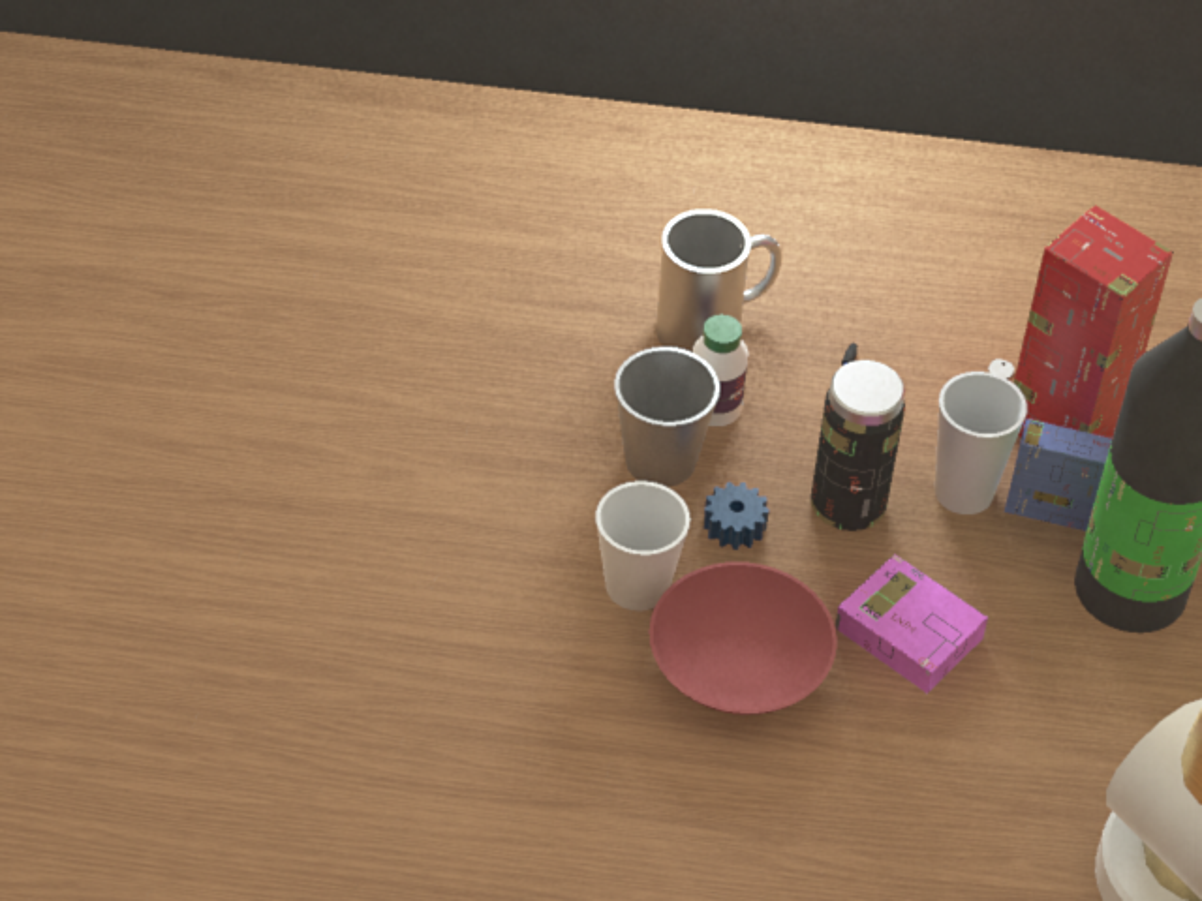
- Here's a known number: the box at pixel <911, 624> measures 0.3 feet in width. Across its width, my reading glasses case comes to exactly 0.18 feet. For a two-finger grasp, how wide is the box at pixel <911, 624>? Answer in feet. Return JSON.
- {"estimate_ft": 0.3}
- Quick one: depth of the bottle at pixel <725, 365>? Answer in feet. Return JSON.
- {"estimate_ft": 7}
